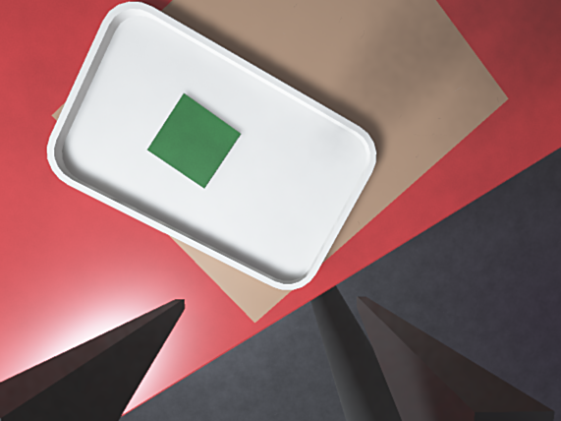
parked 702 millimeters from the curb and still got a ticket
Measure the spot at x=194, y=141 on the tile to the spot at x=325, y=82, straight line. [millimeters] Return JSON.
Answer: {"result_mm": 121}
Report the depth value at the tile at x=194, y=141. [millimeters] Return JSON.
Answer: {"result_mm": 224}
